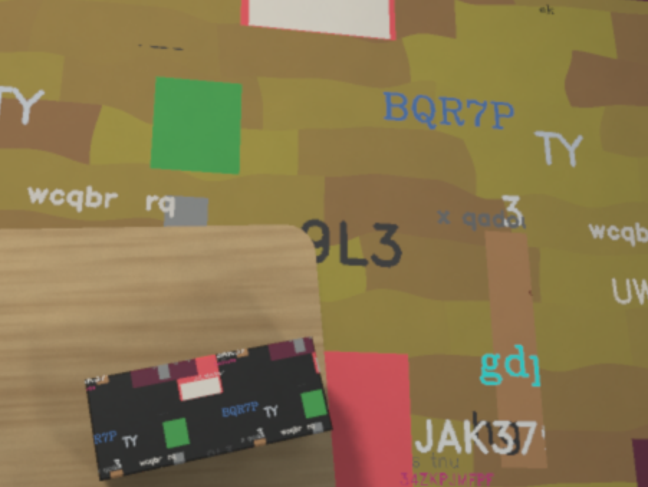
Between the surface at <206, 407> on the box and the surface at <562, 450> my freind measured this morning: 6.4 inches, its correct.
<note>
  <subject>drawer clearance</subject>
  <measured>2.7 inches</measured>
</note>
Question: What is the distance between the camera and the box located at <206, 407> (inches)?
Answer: 11.2 inches

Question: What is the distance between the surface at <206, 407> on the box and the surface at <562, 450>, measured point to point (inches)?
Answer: 6.4 inches

